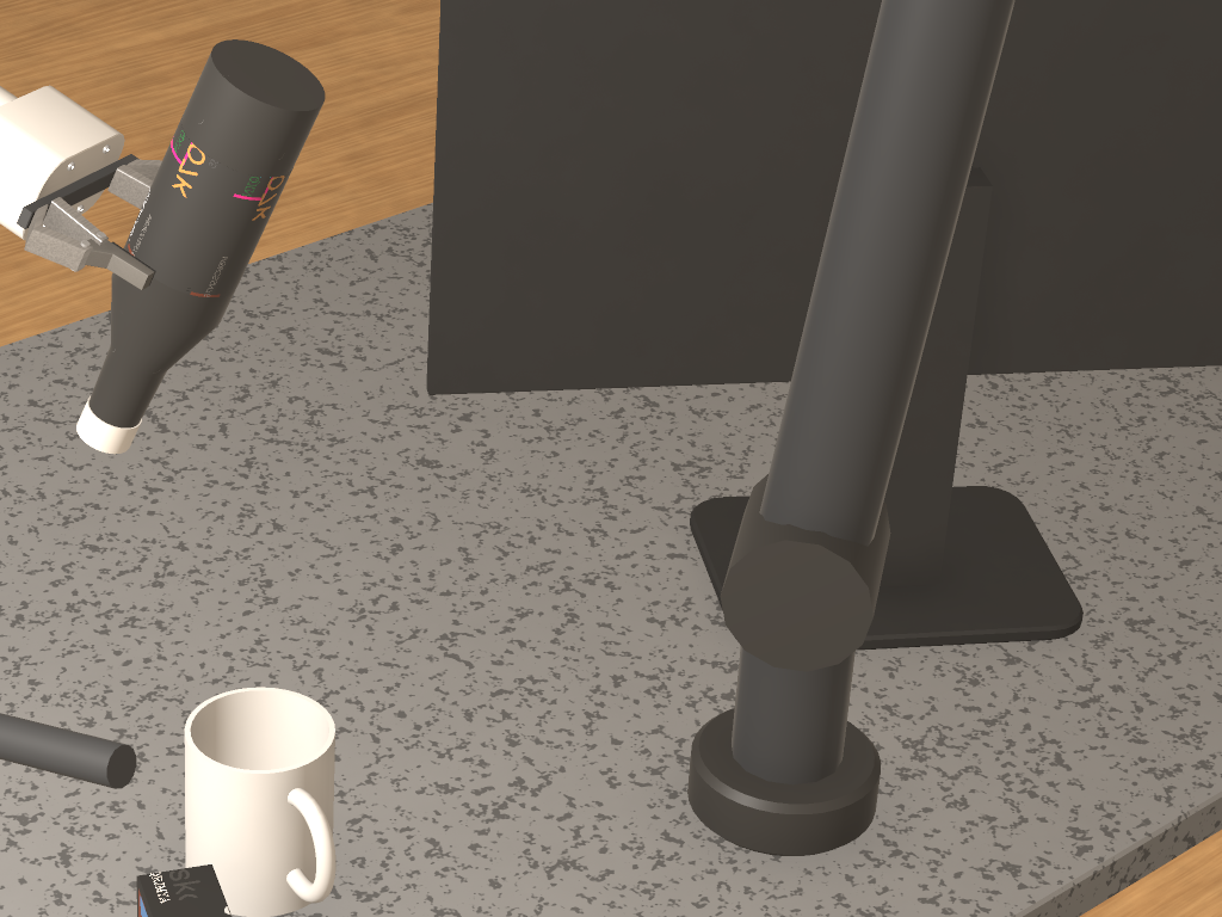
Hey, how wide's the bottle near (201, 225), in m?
roughly 0.06 meters
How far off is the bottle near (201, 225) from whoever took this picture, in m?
Roughly 1.58 meters from the viewpoint.
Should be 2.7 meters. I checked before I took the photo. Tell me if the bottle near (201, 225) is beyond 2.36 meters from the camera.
yes
